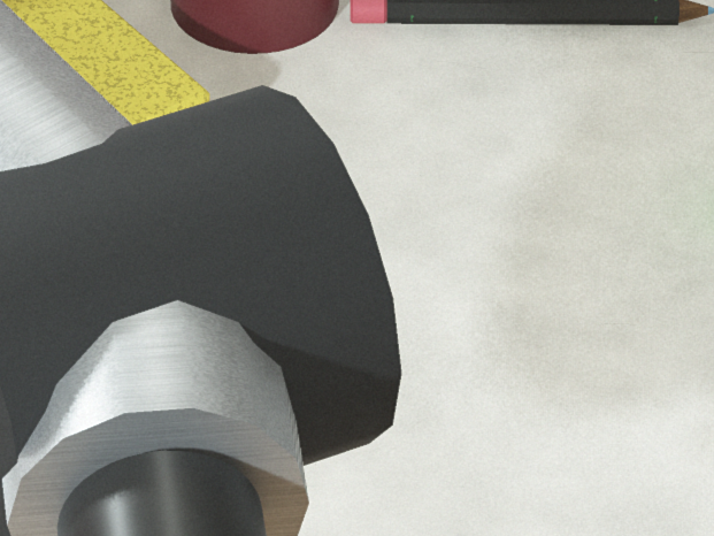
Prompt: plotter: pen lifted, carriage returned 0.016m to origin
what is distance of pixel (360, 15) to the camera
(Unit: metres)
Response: About 1.8m

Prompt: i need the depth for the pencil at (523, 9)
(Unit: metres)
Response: About 1.8m

